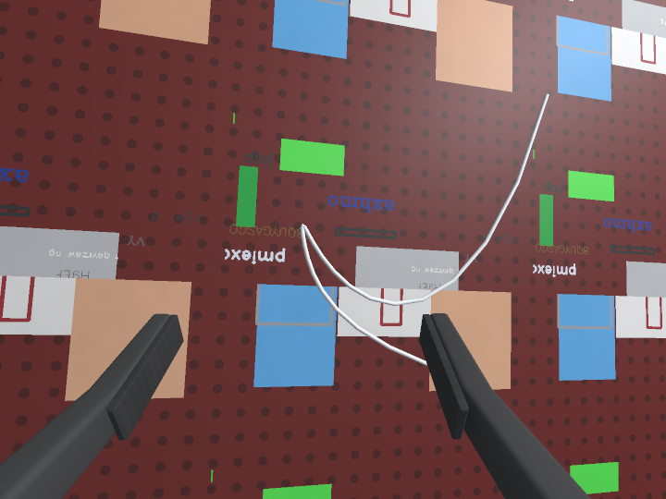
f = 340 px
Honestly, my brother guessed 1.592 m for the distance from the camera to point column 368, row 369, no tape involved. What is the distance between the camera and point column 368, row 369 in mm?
About 245 mm
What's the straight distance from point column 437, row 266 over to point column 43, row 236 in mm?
About 265 mm
